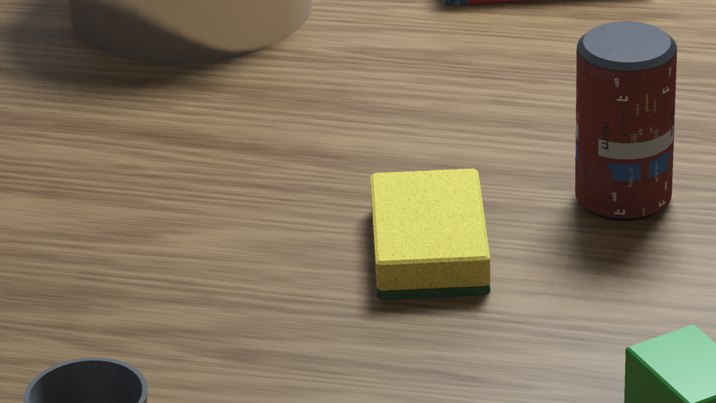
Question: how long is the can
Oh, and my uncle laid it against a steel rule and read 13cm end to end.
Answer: 13cm

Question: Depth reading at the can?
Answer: 152cm

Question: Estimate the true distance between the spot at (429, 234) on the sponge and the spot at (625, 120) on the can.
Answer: 15cm

